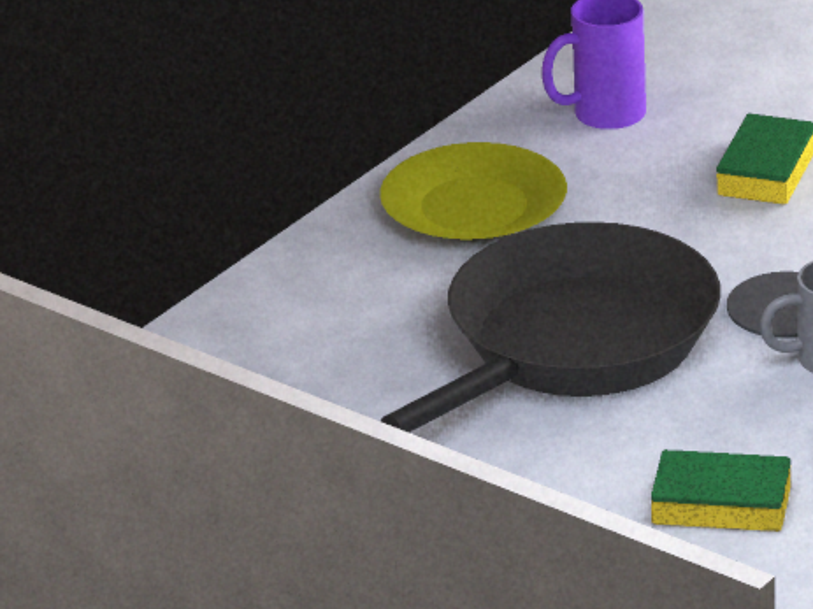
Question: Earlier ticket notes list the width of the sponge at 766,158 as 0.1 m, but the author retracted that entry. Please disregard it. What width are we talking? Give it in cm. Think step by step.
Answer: Depth ≈ 488.9 cm
Edge pixels: (726, 153), (808, 164)
Apparent size = √((808 - 726)² + (164 - 153)²) = 83 px
Focal length ≈ 5320 px
Actual size = depth × apparent size / focal length = 488.9 × 83 / 5320 = 7.6 cm
